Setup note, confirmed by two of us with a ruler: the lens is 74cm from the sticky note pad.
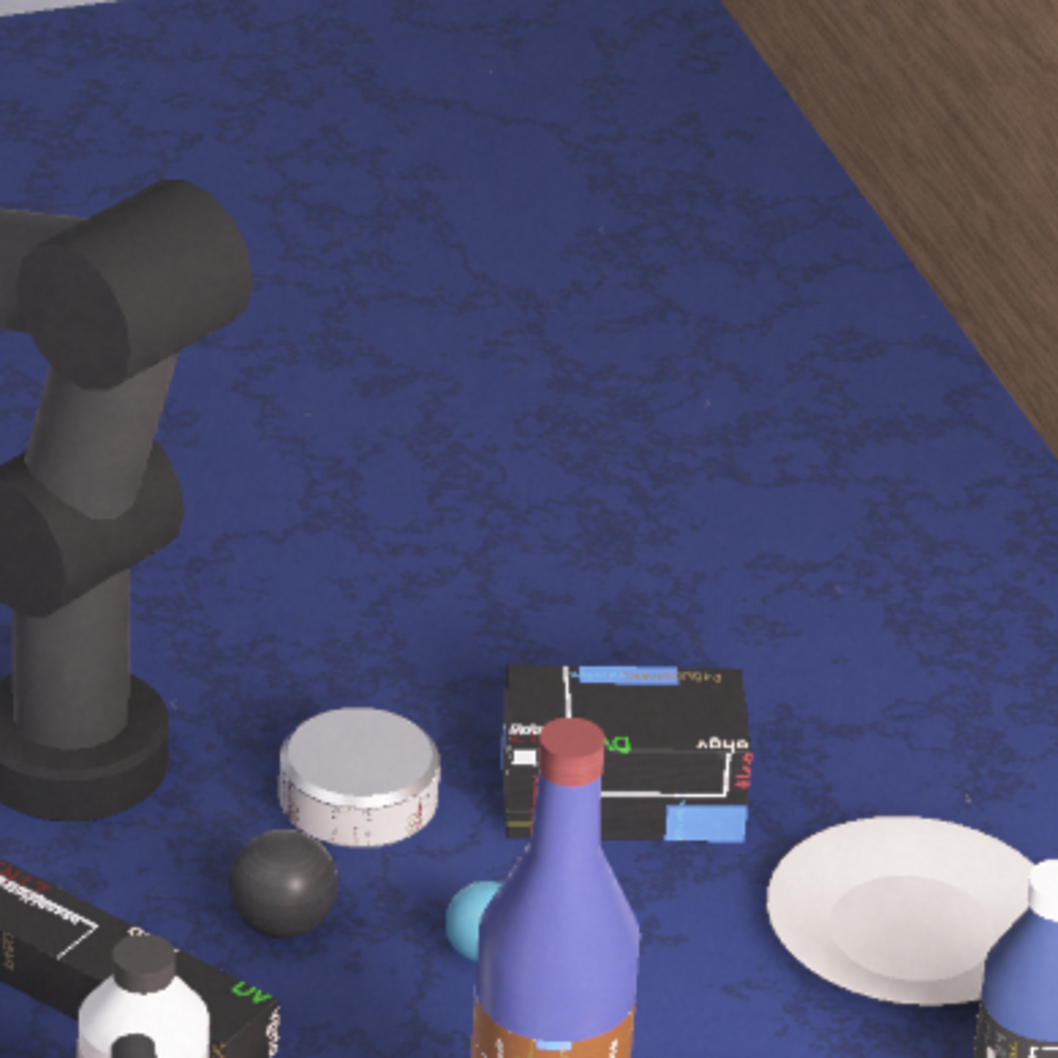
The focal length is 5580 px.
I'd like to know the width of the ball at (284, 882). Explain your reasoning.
Depth ≈ 287.4 cm
Endpoints: (229, 883), (335, 883)
Span in the image = 335 - 229 = 106 px
True span = depth * span in the image / focal length = 287.4 * 106 / 5580 = 5.5 cm
